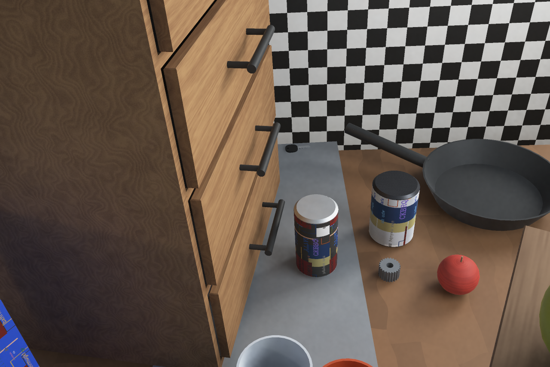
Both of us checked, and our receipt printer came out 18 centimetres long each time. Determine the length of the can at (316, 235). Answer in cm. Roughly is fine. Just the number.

13

